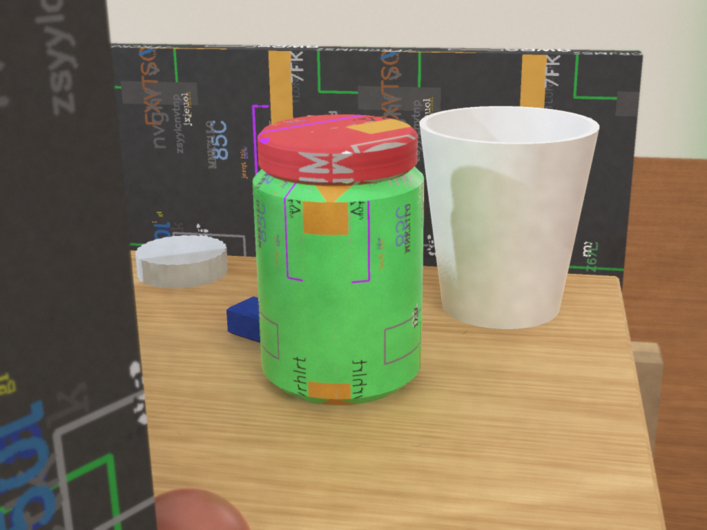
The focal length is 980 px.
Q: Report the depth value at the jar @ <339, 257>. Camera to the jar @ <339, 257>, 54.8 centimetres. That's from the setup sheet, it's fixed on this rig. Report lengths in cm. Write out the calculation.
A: Distance ≈ 54.8 cm (given)
No estimate is needed, so the answer is 54.8 cm.
